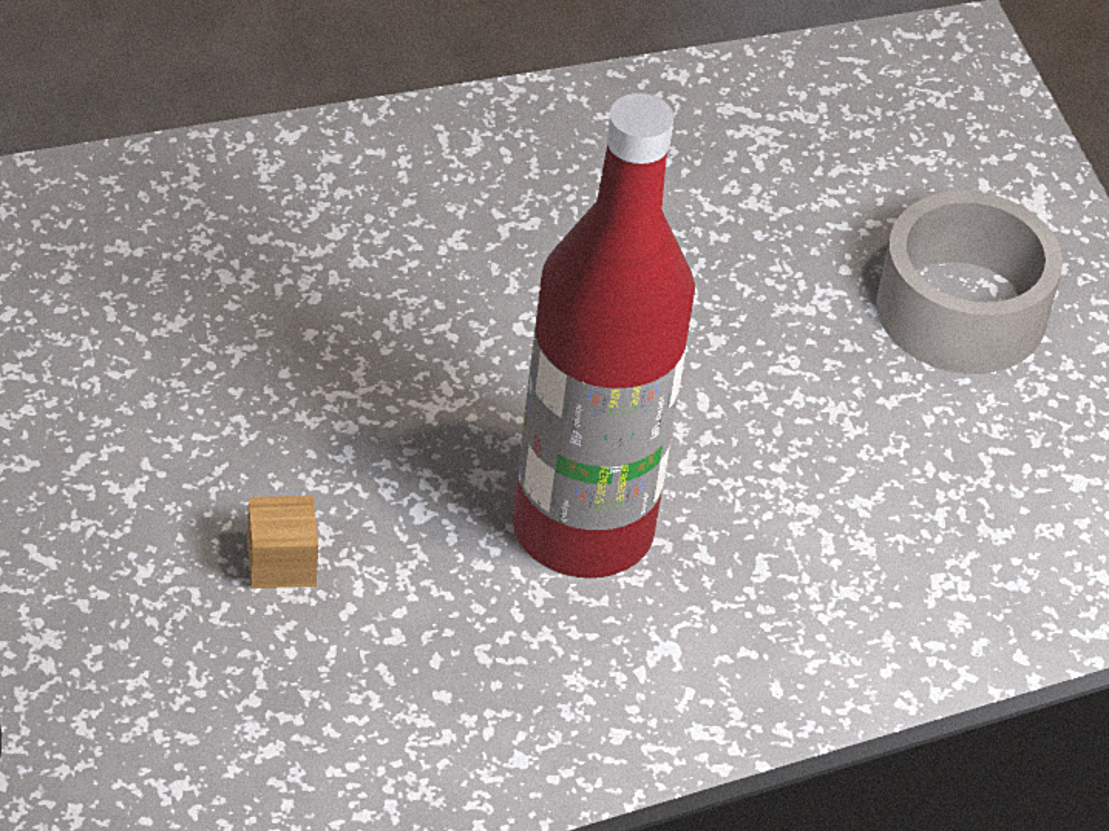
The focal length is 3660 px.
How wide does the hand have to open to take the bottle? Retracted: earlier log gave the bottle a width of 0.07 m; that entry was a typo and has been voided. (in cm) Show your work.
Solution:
Depth ≈ 180.9 cm
Edges: (536, 323), (684, 347)
Span in the image = √((684 - 536)² + (347 - 323)²) = 150 px
True span = depth · span in the image / focal length = 180.9 · 150 / 3660 = 7.4 cm
